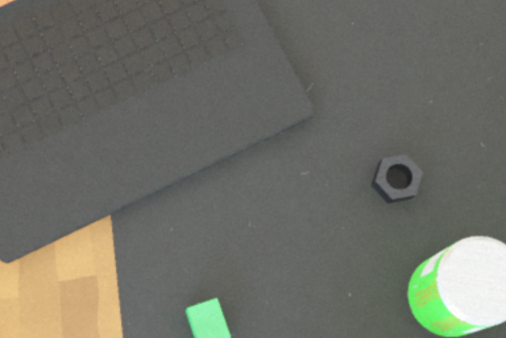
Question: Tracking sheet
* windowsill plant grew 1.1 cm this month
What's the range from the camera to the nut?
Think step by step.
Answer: Physical size ≈ 4.4 cm
Edge pixels: (379, 194), (414, 162)
Size in pixels = √((414 - 379)² + (194 - 162)²) = 47 px
Focal length ≈ 1270 px
Depth = focal length · physical size / size in pixels = 1270 · 4.4 / 47 = 118.9 cm
